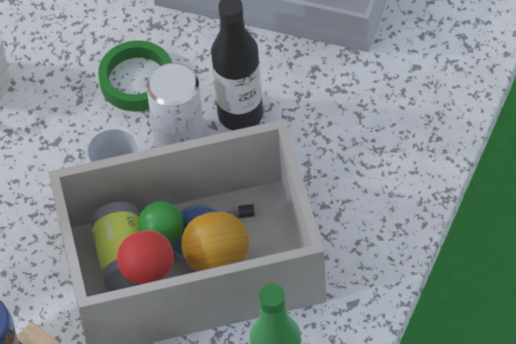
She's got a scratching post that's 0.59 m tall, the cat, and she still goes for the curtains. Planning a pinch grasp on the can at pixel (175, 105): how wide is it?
around 0.06 m

